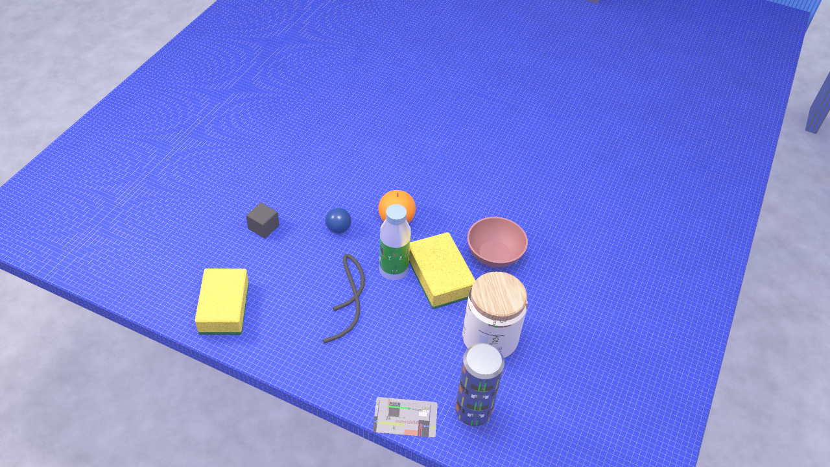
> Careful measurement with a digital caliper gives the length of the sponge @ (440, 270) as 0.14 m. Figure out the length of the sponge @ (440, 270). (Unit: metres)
0.14 m
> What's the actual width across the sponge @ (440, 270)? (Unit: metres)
0.09 m
